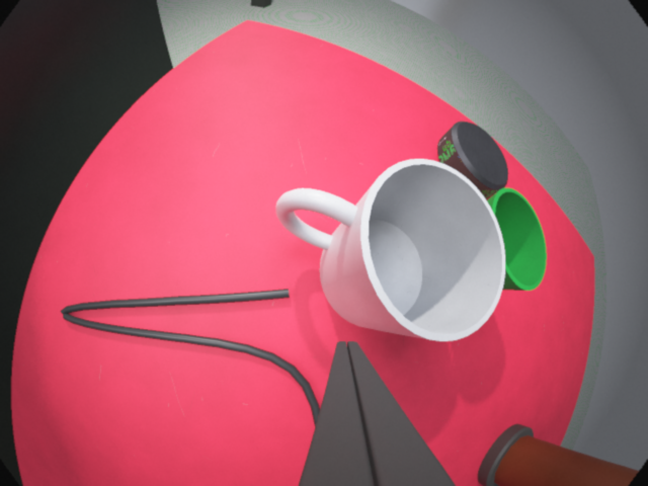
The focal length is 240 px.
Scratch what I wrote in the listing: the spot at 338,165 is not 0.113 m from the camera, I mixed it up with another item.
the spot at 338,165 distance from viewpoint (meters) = 0.195
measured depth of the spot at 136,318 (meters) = 0.133
